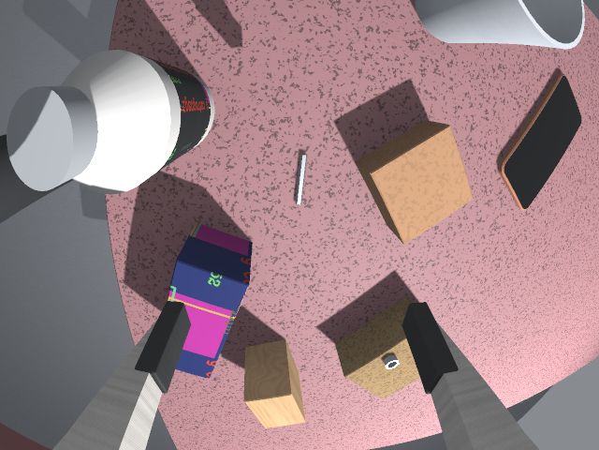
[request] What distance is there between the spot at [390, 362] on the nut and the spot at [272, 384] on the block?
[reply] roughly 10.8 centimetres
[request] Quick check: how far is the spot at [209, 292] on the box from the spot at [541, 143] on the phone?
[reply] Estimated: 32.6 centimetres.
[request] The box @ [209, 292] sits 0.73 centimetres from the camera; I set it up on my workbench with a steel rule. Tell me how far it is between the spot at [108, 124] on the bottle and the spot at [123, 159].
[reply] About 1.5 centimetres, straight-line.
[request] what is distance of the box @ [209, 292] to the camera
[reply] Roughly 16.8 centimetres. The 0.73 centimetres figure must have the wrong number or unit.
